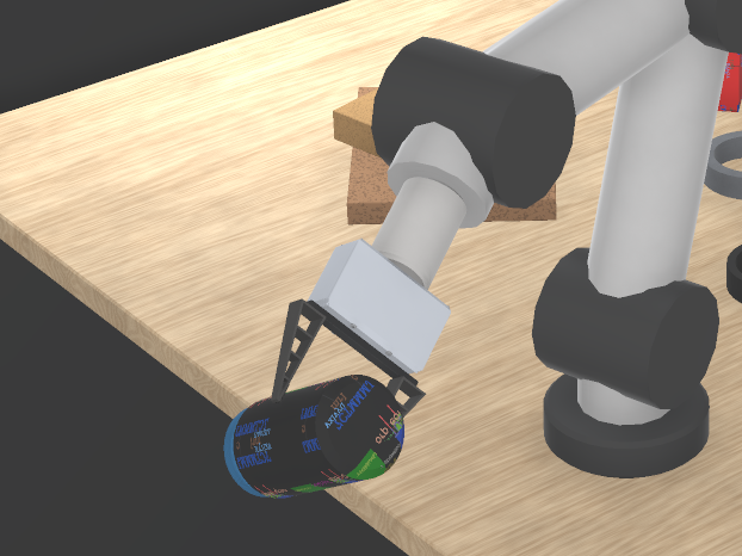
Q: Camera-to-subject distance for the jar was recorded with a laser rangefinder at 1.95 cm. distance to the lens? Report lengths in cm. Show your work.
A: 1.95 cm can't be right, so I'll go by the picture.
True size ~ 7.1 cm
Endpoints: (301, 388), (326, 489)
Size in pixels = sqrt((326 - 301)**2 + (489 - 388)**2) = 104 px
Focal length ~ 2840 px
Depth = focal length * true size / size in pixels = 2840 * 7.1 / 104 = 193.9 cm
